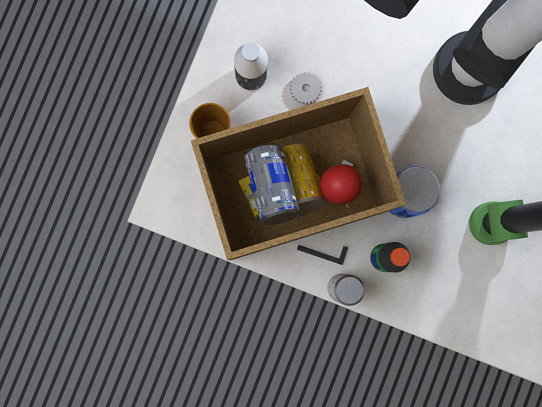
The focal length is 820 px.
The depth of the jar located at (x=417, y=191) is 141 cm.
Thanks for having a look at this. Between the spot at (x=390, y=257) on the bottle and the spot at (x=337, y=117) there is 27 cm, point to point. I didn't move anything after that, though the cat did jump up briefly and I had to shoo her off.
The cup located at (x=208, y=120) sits 144 cm from the camera.
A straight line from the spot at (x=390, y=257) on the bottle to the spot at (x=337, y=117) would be 27 cm long.
